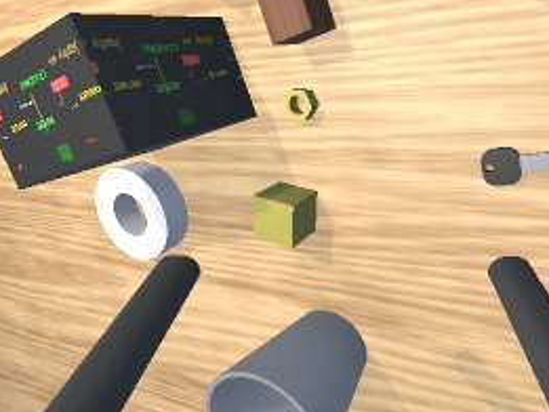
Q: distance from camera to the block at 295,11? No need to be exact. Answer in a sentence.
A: The block at 295,11 has a depth from the camera of 21 cm.
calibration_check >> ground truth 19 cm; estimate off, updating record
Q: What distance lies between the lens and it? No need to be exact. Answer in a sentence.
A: The block at 295,11 is at a depth of 19 cm.
